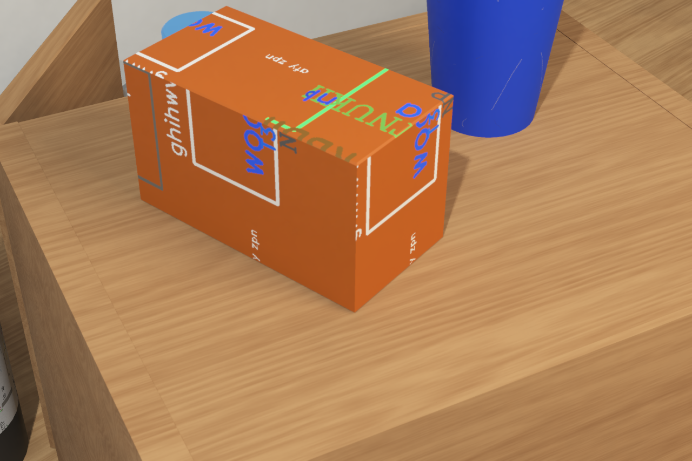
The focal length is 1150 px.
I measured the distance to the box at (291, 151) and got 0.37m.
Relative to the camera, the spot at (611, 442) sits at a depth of 0.417m.
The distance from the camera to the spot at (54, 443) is 0.609m.
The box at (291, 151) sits 0.37m from the camera.
